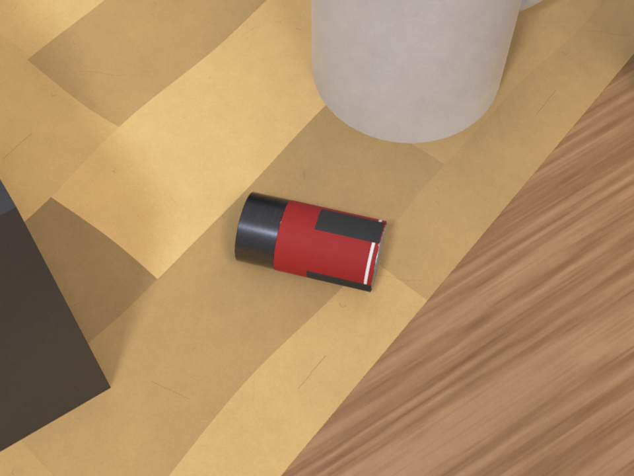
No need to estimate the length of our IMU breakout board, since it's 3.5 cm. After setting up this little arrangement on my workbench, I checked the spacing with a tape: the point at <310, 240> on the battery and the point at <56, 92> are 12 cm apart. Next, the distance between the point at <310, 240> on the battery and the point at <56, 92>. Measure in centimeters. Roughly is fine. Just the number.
12

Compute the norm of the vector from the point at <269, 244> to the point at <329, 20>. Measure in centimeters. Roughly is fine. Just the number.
7

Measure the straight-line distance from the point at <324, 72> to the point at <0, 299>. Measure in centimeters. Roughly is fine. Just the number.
15

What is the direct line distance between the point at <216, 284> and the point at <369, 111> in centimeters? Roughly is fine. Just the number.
8

